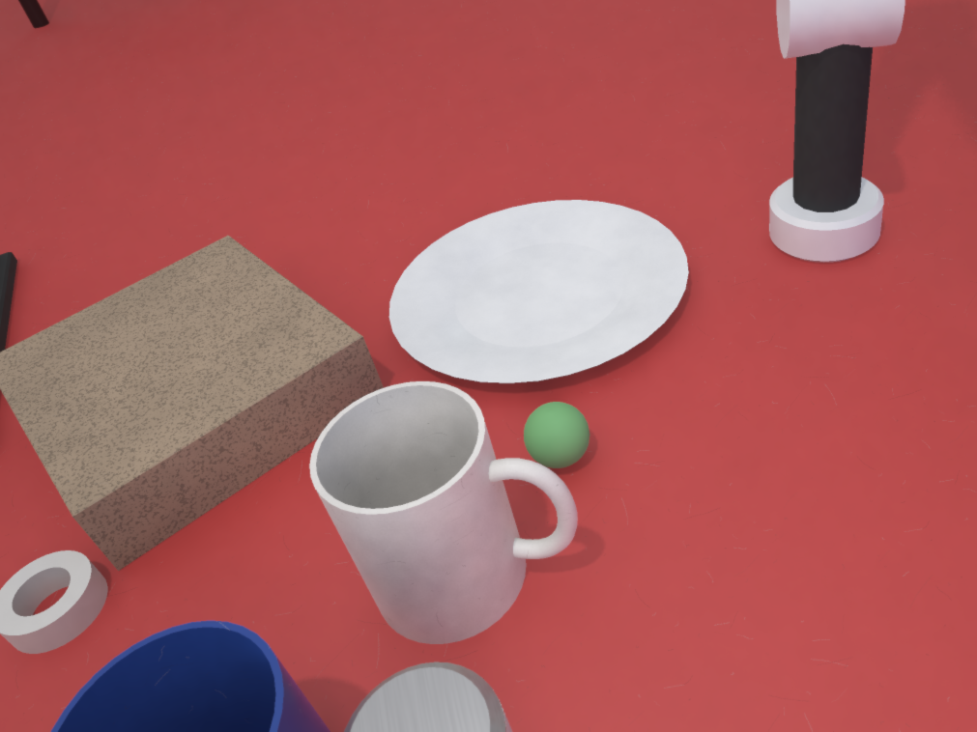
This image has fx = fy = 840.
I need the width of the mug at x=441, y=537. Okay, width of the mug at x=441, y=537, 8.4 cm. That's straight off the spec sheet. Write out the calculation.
Real size = 8.4 cm (your figure)
Answer: 8.4 cm
